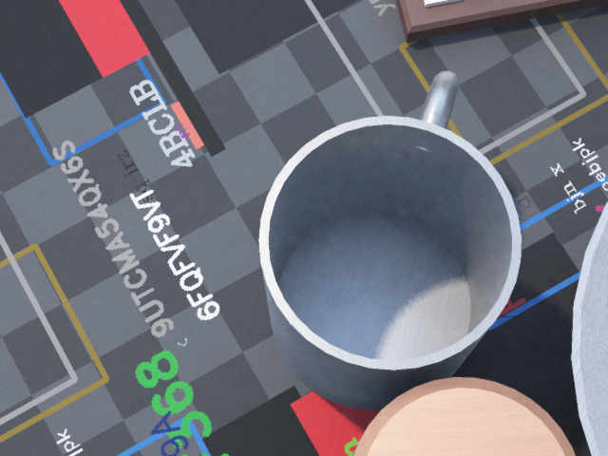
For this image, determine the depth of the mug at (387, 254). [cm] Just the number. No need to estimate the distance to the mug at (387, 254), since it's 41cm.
41
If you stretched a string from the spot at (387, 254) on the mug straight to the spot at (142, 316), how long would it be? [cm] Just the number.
8
